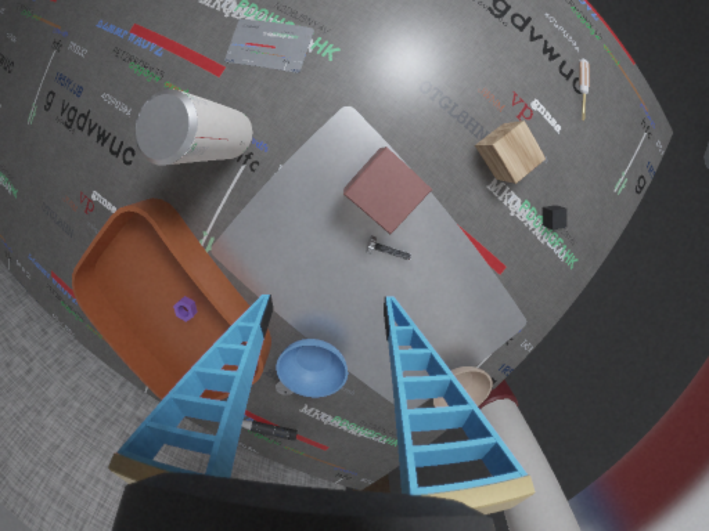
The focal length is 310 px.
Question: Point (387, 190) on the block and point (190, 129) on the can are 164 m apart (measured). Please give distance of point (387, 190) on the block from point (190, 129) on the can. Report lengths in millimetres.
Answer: Roughly 164 mm. The 164 m figure must have the wrong number or unit.

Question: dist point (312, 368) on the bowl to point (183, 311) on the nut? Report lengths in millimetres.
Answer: Approximately 184 mm.

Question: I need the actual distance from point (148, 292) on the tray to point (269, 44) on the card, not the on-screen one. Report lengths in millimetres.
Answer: Approximately 335 mm.

